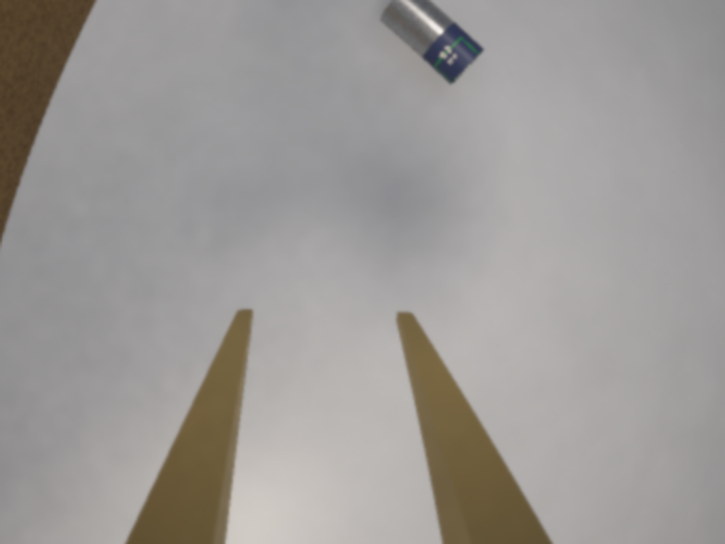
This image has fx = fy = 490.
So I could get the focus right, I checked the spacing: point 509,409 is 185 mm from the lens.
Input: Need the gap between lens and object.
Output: 185 mm
